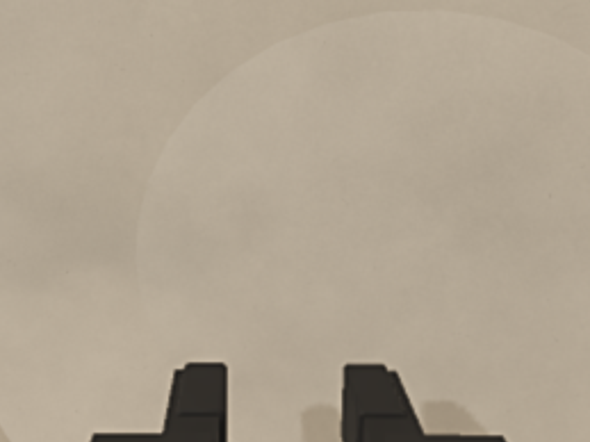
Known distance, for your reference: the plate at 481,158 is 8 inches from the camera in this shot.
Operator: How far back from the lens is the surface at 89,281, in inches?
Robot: The camera sees the surface at 89,281 at a depth of 9 inches.
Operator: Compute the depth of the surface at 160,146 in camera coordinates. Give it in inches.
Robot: The distance between the lens and the surface at 160,146 is 8 inches.
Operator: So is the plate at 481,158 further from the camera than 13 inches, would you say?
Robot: no
